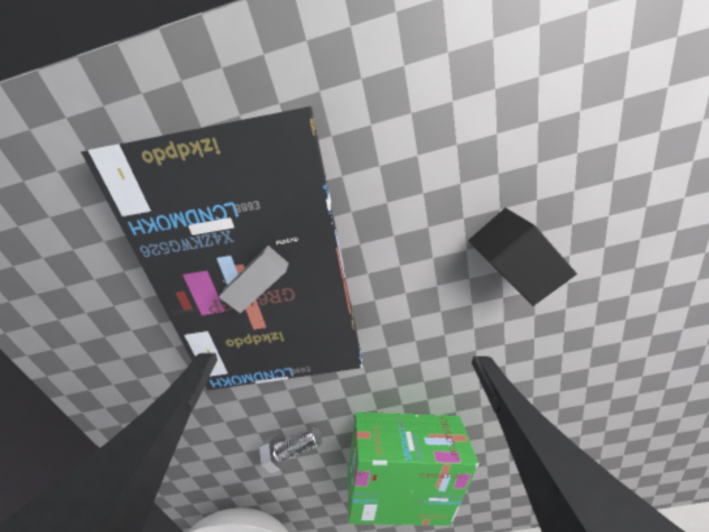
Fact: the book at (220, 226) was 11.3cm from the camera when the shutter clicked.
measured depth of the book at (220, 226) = 11.3cm.
